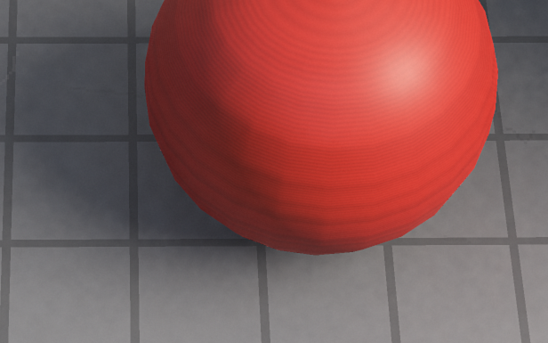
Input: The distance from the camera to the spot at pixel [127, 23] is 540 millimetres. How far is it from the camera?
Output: 540 millimetres.
